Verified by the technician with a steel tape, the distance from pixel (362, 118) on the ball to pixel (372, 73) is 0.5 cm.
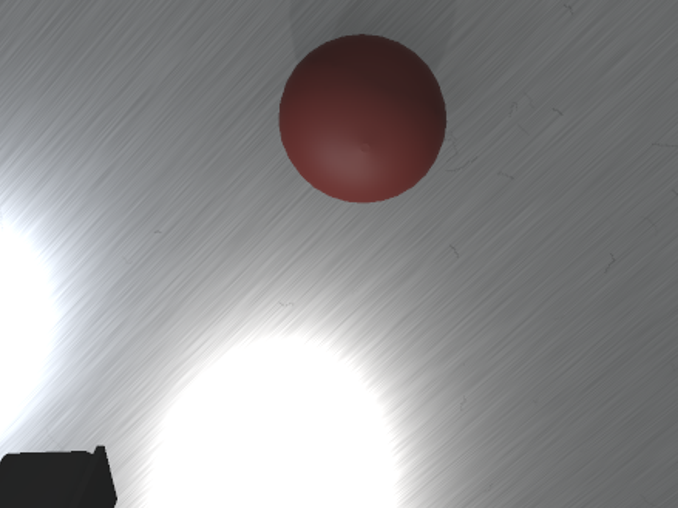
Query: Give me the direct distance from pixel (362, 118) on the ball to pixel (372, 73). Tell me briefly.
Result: Straight line: 0.5 cm.
